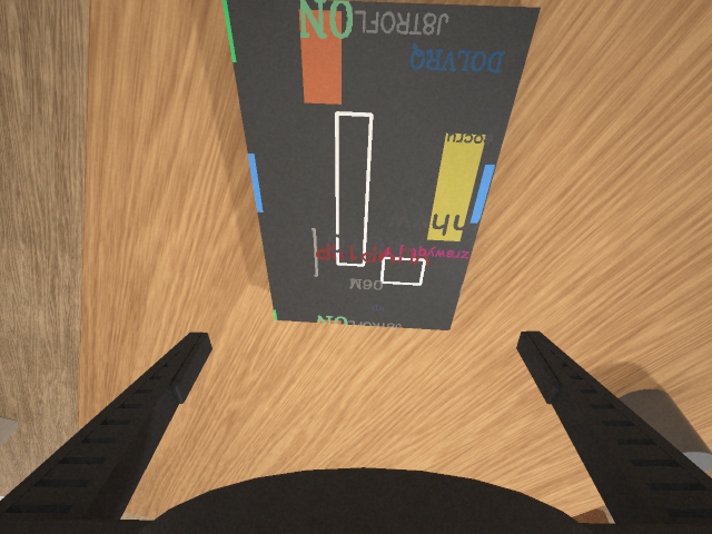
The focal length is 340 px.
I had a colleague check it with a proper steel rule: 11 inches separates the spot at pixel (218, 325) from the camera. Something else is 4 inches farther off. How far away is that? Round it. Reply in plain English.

Going by the figure you gave, it's 15 inches.

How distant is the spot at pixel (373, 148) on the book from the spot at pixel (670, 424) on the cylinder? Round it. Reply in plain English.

The spot at pixel (670, 424) on the cylinder and the spot at pixel (373, 148) on the book are 13 inches apart.

